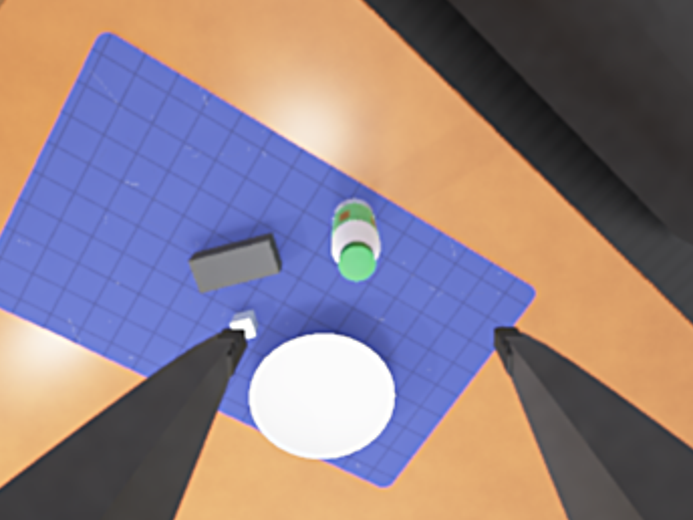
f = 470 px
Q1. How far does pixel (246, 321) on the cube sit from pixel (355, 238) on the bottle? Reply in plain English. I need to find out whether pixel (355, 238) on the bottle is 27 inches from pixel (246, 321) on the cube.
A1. 7.2 inches

